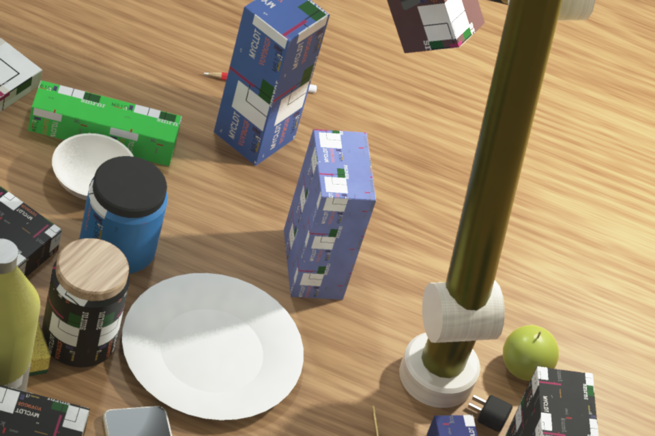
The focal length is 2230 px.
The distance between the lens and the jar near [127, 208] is 2.41 meters.
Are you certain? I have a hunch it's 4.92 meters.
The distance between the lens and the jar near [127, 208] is 2.41 meters.
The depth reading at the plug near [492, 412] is 2.44 meters.
